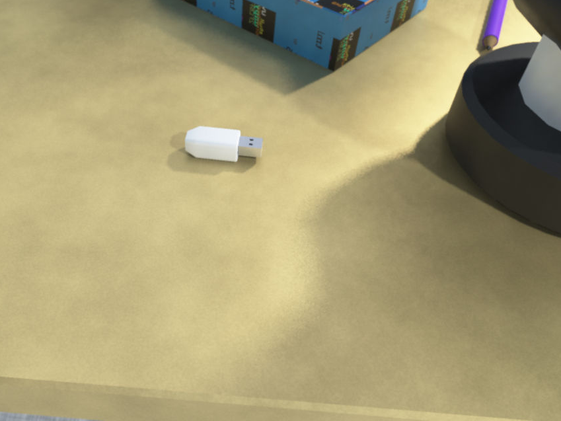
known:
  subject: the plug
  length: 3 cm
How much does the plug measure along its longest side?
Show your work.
True span ≈ 3.0 cm (given)
There's nothing to calculate: the length is 3.0 cm.
